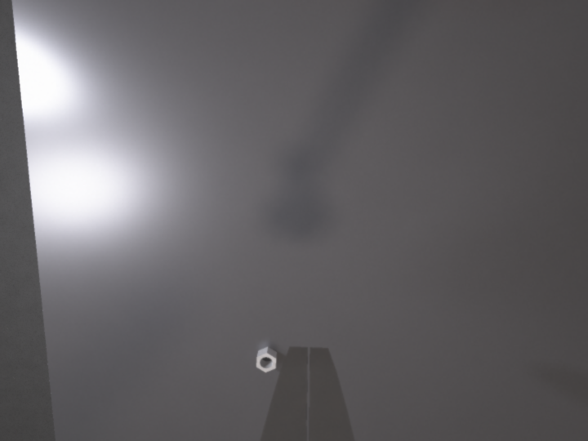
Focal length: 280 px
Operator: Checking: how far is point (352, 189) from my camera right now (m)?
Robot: 0.168 metres, roughly.
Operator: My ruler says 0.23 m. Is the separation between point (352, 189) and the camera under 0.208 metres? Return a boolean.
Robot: false
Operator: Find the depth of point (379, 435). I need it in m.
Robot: Depth: 0.278 metres.
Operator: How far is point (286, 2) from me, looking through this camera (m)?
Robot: The camera is 0.204 metres from point (286, 2).
